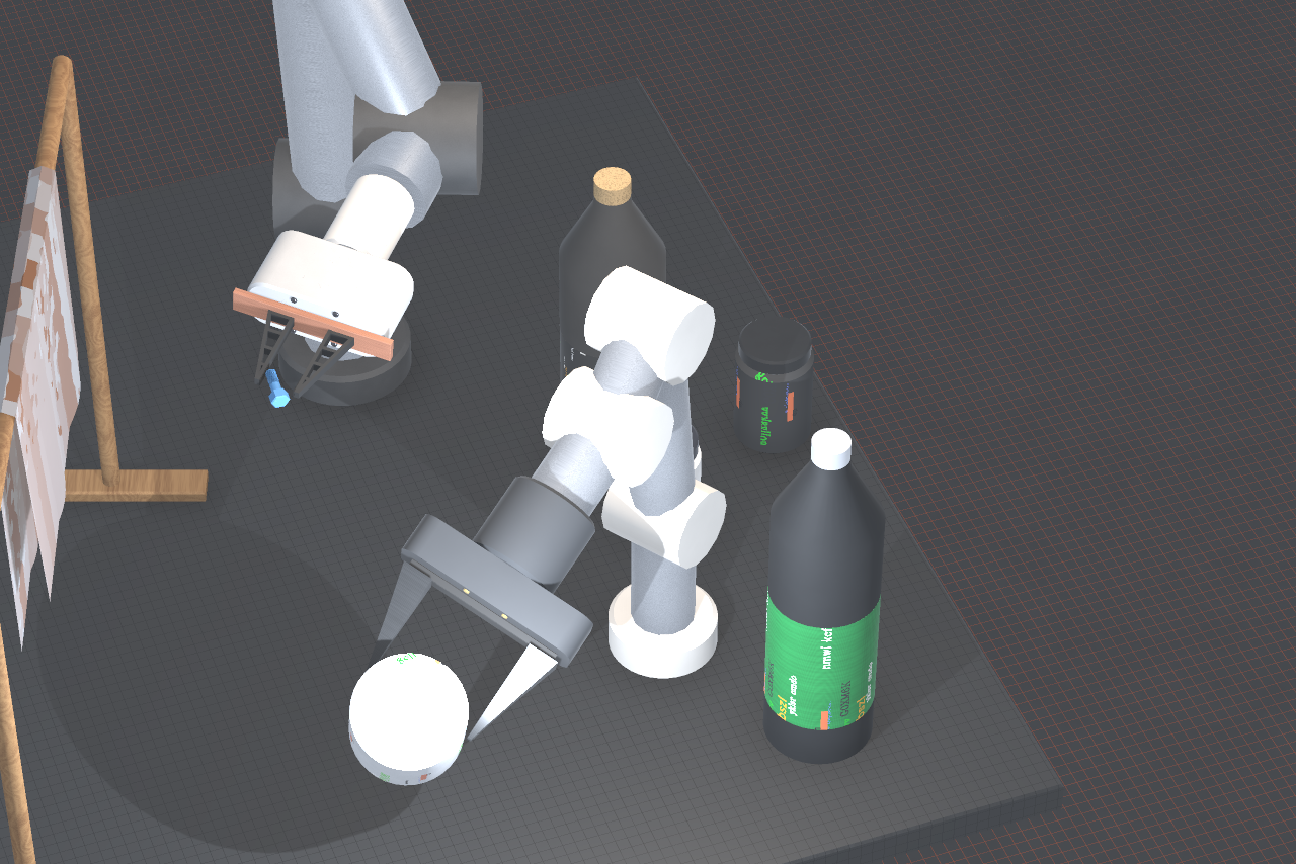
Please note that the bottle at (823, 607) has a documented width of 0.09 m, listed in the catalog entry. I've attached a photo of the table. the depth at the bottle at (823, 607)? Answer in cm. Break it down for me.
Physical span: about 9.0 cm (from the question)
Opposite edges: (768, 593), (880, 598)
Span in pixels = sqrt((880 - 768)^2 + (598 - 593)^2) = 112 px
Focal length: about 4080 px
Depth = focal length * physical span / span in pixels = 4080 * 9.0 / 112 = 327.9 cm
